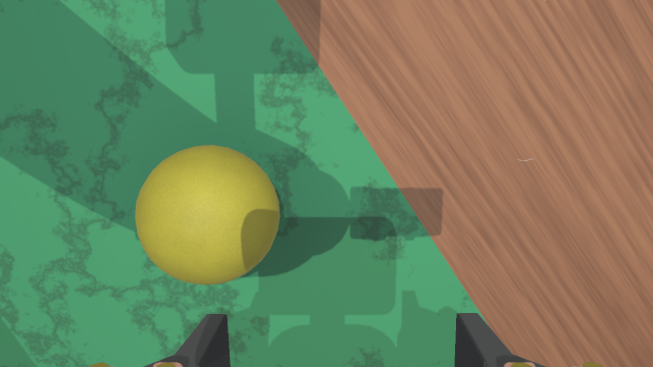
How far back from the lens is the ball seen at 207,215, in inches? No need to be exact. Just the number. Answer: 7
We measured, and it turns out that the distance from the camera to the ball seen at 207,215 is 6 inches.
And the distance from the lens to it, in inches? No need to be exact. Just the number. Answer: 6
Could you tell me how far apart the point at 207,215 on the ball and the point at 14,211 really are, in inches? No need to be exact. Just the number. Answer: 5
